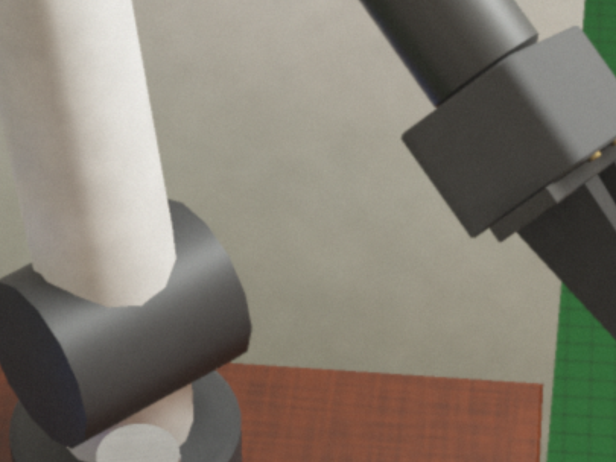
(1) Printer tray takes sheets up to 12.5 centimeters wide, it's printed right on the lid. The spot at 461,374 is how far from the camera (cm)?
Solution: Seen from the camera, the spot at 461,374 lies at a depth of 159.3 centimeters.
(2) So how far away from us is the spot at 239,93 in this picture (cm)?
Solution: Along the camera's viewing axis, the spot at 239,93 is 145.5 centimeters out.
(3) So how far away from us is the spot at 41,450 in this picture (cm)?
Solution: The distance from the camera to the spot at 41,450 is 127.1 centimeters.
